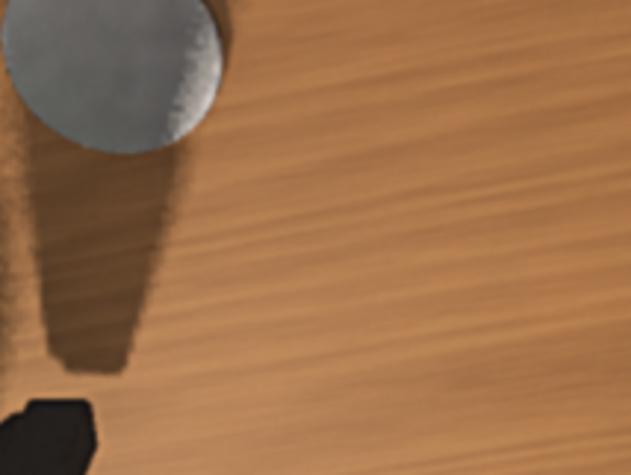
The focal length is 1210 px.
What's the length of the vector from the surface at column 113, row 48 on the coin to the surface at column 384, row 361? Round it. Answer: About 0.04 m
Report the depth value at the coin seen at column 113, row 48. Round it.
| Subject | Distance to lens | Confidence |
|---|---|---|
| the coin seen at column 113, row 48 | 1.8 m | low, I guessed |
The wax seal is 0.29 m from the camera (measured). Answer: About 0.11 m
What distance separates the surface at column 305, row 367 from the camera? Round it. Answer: About 0.13 m
